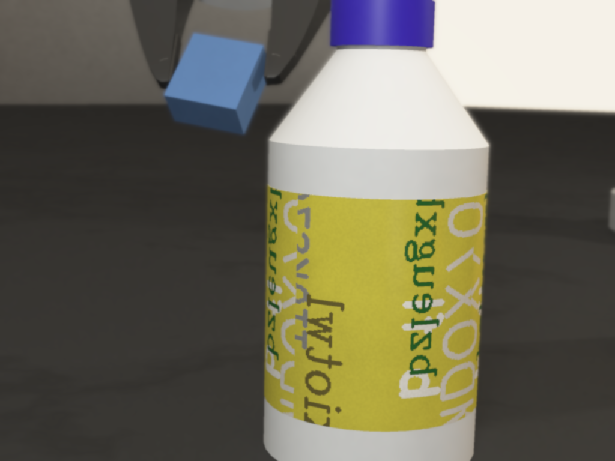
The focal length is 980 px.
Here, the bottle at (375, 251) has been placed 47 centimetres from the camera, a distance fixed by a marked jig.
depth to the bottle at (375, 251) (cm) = 47
